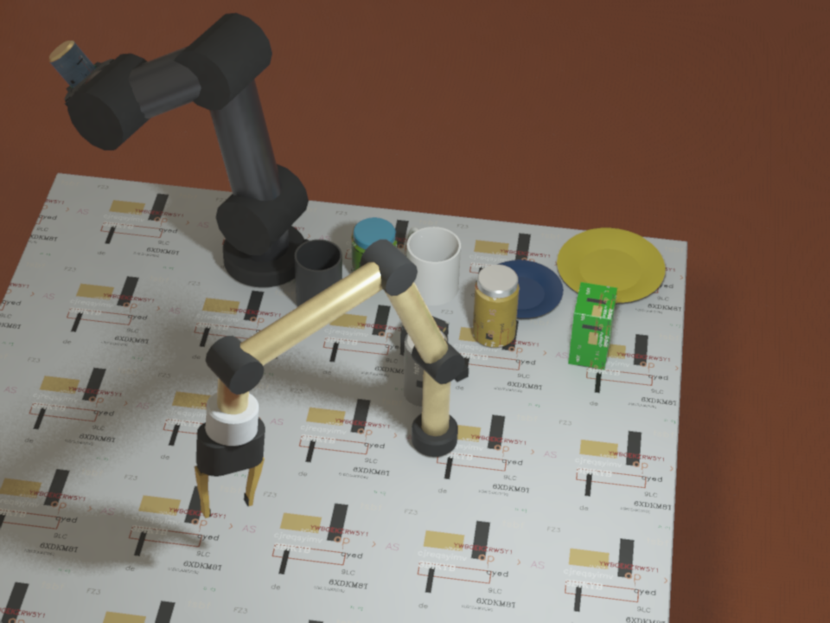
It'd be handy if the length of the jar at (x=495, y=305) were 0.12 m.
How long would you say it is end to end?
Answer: about 0.14 m
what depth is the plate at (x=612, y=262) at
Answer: about 3.1 m
